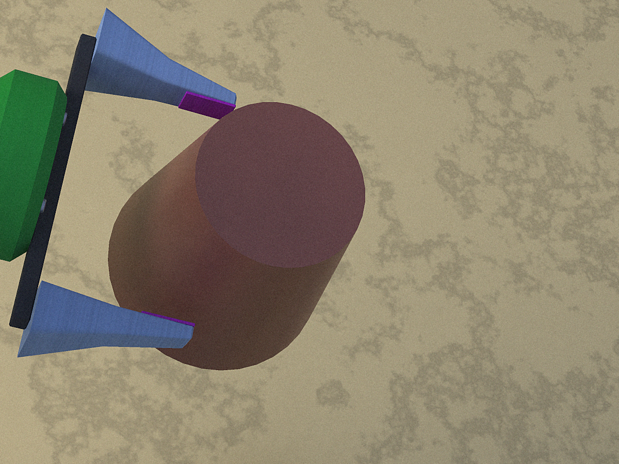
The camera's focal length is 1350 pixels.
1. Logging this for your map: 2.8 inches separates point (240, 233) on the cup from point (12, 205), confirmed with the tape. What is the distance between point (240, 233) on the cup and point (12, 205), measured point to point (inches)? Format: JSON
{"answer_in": 2.8}
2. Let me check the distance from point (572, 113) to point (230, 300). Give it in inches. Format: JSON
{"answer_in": 21.3}
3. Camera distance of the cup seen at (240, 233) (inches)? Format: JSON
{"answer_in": 16.4}
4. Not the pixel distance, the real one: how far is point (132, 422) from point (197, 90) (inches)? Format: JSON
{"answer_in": 11.9}
